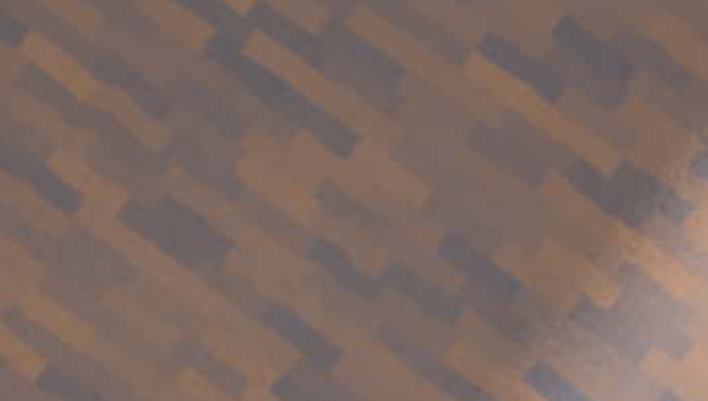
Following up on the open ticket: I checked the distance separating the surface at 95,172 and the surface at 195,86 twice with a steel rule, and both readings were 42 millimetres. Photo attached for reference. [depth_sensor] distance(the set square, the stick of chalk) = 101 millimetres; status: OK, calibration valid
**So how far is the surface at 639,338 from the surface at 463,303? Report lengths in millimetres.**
Approximately 55 millimetres.

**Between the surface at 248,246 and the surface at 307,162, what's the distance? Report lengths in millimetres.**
Approximately 33 millimetres.

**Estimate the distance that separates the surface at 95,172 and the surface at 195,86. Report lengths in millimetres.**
42 millimetres.

